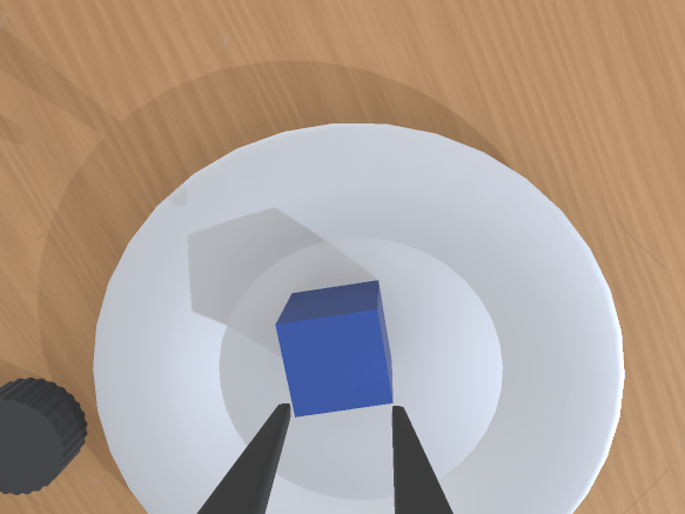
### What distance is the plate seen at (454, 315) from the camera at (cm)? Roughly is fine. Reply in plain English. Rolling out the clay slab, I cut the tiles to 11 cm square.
Looks like 23 cm.

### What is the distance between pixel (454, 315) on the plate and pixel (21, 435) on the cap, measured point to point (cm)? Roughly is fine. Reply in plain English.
About 19 cm, straight-line.

